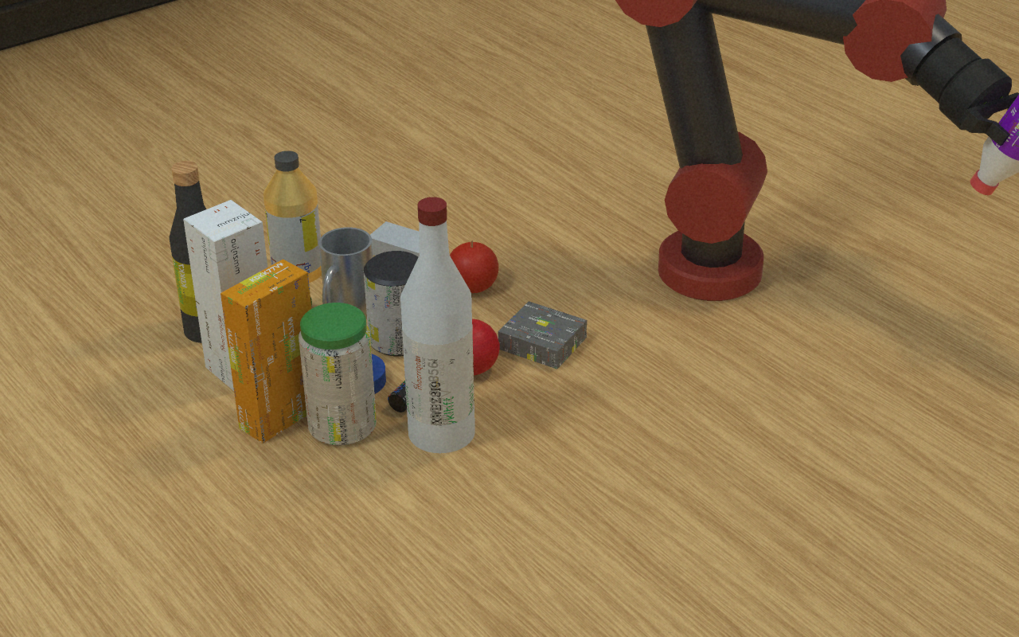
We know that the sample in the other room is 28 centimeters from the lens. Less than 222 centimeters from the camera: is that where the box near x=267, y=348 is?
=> yes
